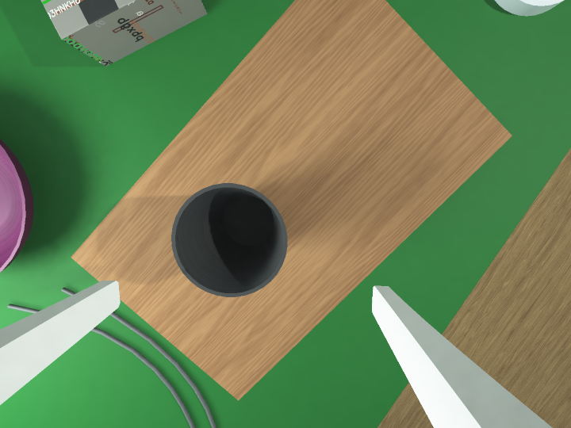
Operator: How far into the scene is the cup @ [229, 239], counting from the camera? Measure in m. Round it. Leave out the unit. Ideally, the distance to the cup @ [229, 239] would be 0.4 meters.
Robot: 0.31
